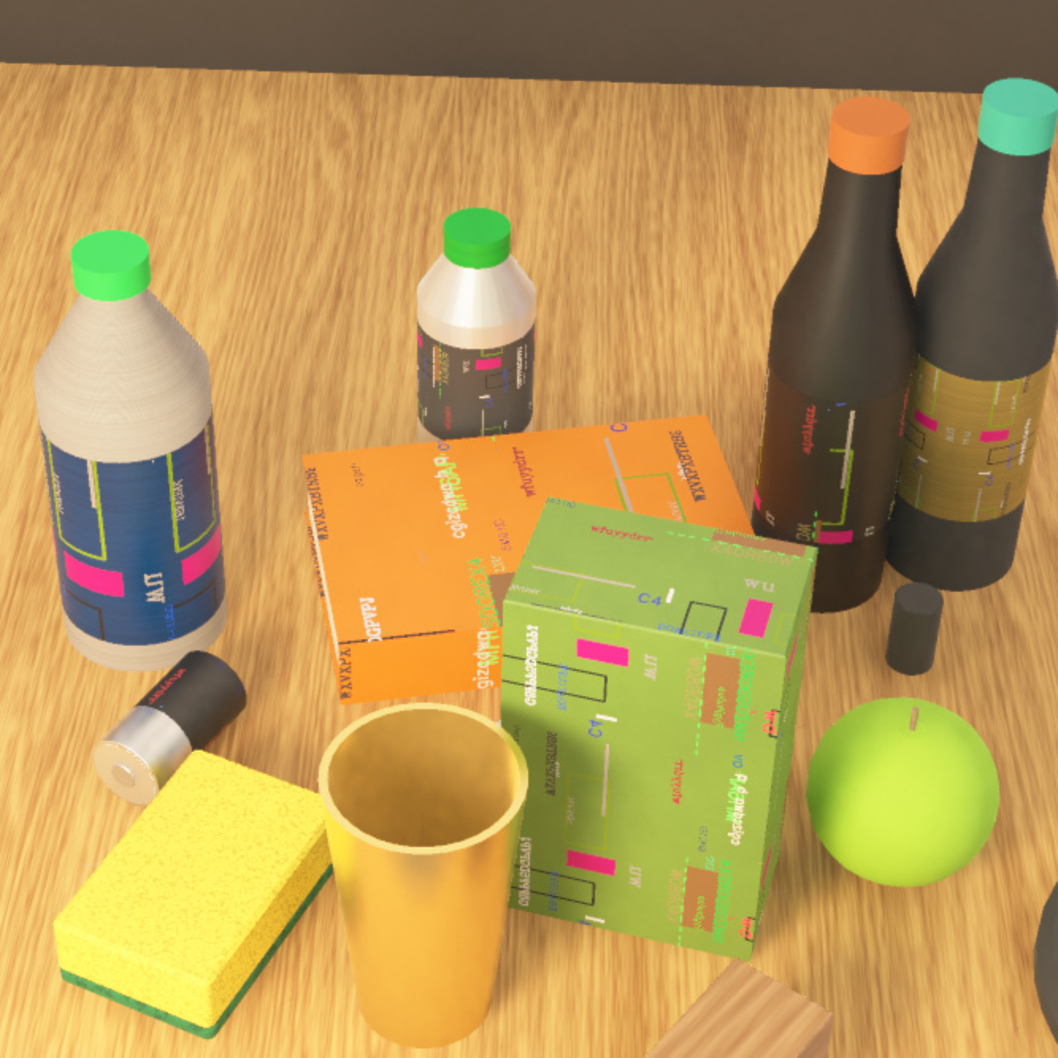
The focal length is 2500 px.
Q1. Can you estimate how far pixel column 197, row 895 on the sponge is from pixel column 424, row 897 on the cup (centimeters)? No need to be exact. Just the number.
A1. 12

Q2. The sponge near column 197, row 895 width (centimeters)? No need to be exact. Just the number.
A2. 7

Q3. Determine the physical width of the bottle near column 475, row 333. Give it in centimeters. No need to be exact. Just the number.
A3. 5

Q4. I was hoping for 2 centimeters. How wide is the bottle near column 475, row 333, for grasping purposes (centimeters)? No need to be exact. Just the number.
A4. 5

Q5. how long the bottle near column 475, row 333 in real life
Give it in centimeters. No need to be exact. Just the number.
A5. 11

